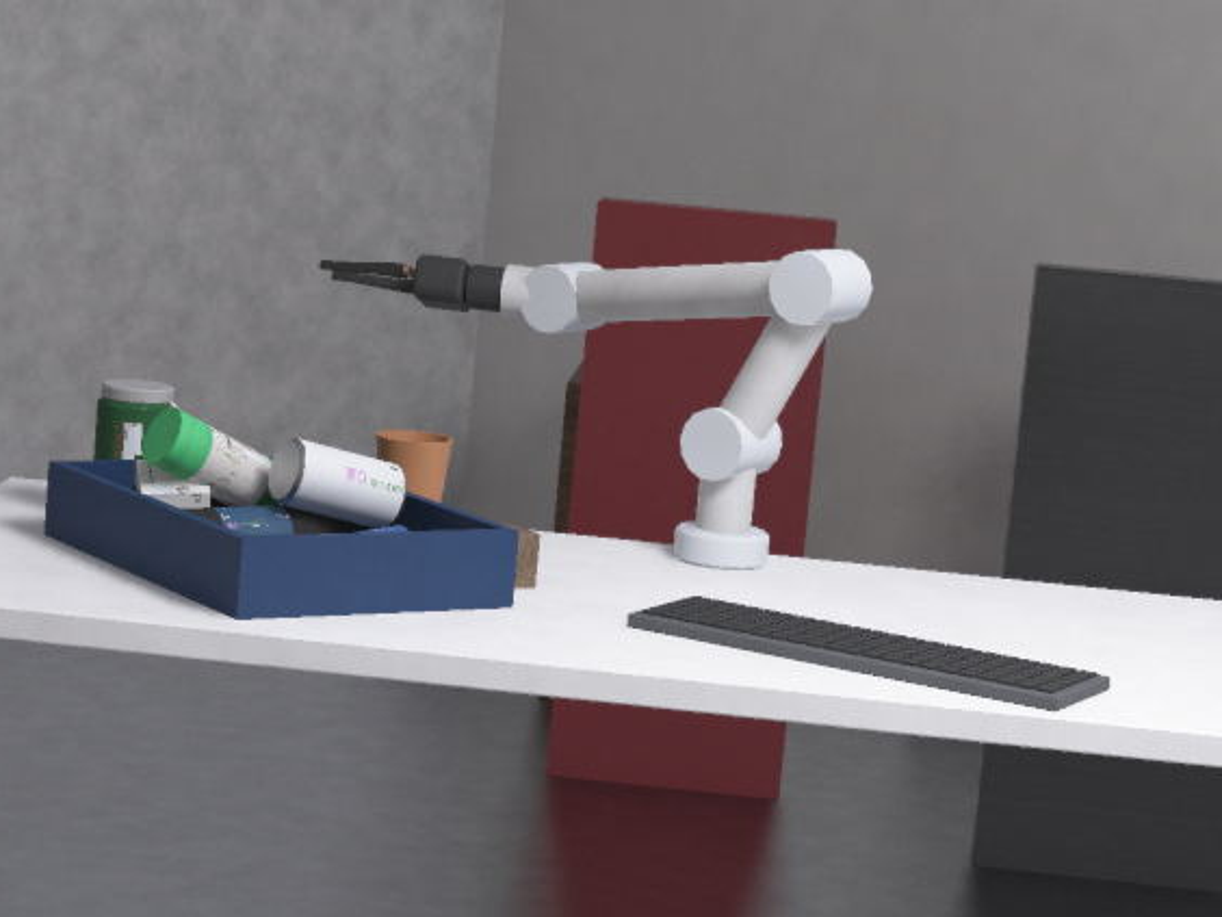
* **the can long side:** 0.4 ft.
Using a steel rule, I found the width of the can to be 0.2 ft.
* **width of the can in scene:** 0.2 ft.
